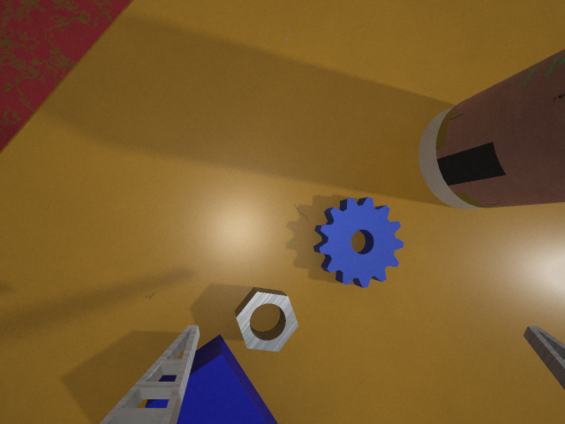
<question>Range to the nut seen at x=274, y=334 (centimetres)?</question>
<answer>15.7</answer>
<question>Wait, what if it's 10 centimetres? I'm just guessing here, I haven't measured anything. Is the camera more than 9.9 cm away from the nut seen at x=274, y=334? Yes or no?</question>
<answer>Yes</answer>
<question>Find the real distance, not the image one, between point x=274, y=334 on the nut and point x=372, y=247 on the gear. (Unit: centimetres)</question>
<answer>6.5</answer>
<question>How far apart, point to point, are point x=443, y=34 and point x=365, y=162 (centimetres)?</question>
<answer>9.4</answer>
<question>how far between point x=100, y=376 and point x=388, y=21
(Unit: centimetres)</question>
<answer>23.6</answer>
